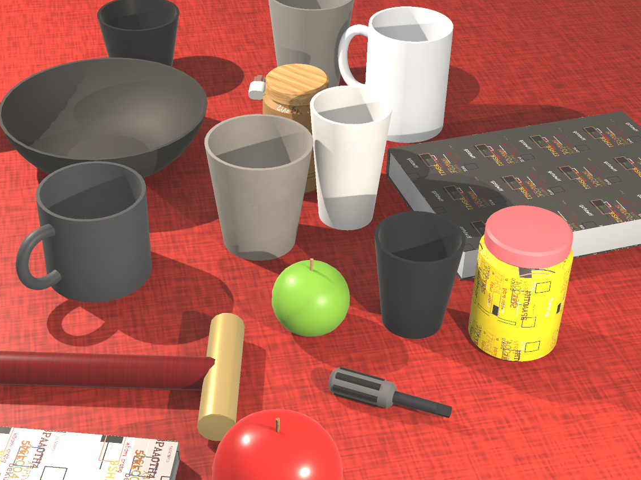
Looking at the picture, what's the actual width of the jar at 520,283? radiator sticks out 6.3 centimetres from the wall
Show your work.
Depth ≈ 85.1 cm
Edge pixels: (475, 277), (567, 290)
Span in pixels = √((567 - 475)² + (290 - 277)²) = 93 px
Focal length ≈ 1140 px
Physical span = depth × span in pixels / focal length = 85.1 × 93 / 1140 = 6.9 cm
